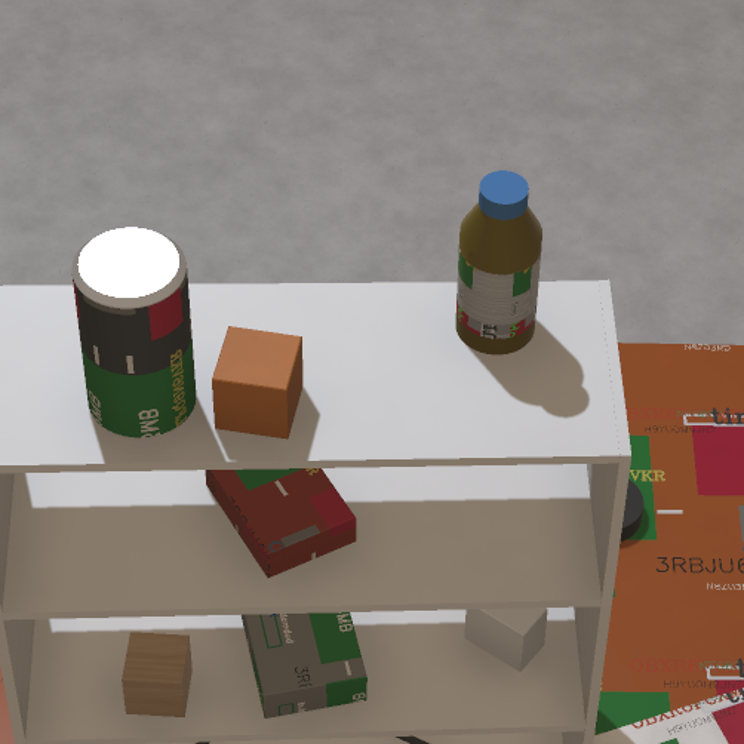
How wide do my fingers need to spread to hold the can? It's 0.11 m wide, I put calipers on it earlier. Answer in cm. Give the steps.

Physical span = 11.0 cm (as stated)
Answer: 11.0 cm
